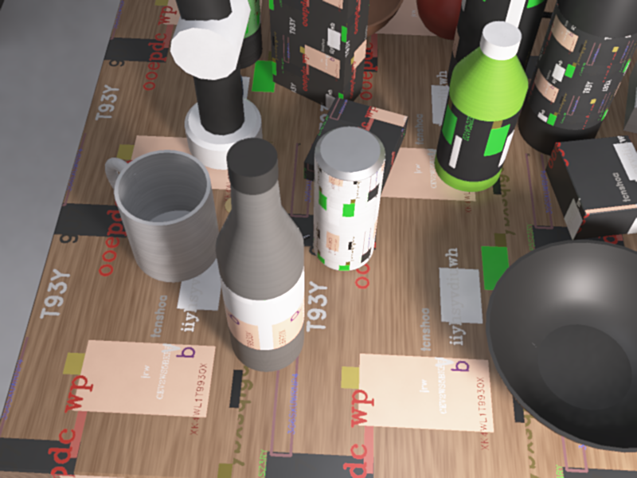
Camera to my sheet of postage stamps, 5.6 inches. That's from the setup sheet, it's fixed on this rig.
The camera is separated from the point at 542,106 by 28.7 inches.
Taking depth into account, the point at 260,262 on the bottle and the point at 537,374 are 10.3 inches apart.
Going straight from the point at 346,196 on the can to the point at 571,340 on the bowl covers 8.9 inches.
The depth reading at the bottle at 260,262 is 20.1 inches.
